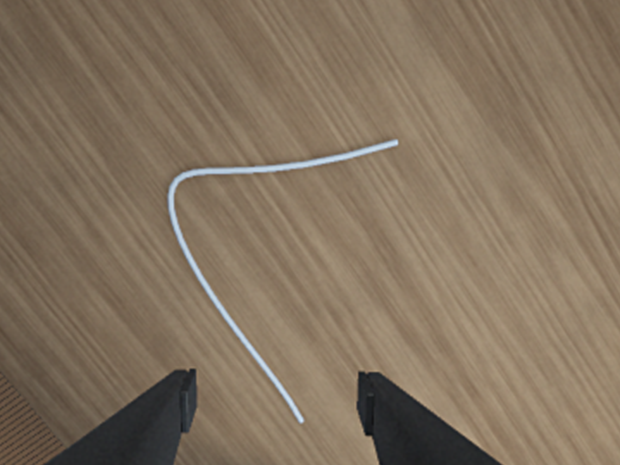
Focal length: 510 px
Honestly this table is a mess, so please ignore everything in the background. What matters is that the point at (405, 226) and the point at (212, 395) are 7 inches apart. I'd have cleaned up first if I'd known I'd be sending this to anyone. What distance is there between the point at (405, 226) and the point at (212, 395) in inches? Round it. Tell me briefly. The 3D distance between the point at (405, 226) and the point at (212, 395) comes to 7 inches.
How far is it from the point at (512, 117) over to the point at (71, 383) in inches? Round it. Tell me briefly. Measured point to point, the point at (512, 117) and the point at (71, 383) are 14 inches apart.
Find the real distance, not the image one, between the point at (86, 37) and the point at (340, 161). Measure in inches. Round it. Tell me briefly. Measured point to point, the point at (86, 37) and the point at (340, 161) are 7 inches apart.
